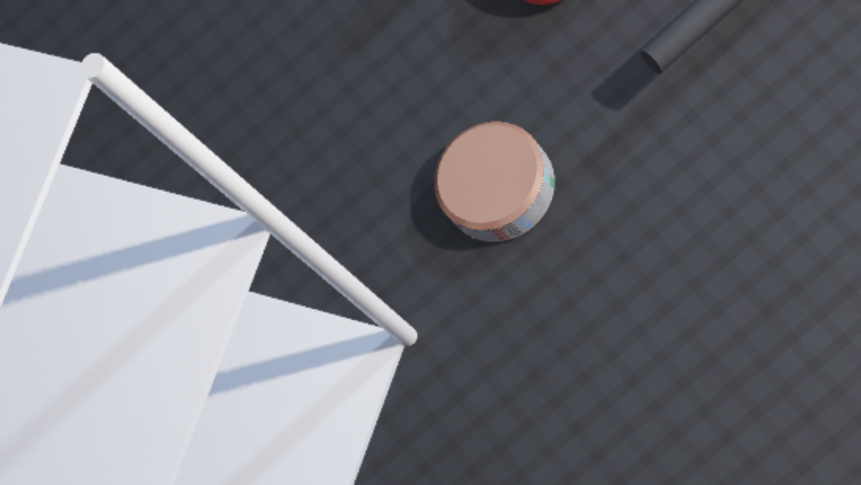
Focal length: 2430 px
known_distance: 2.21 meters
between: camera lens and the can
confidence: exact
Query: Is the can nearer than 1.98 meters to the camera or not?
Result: No
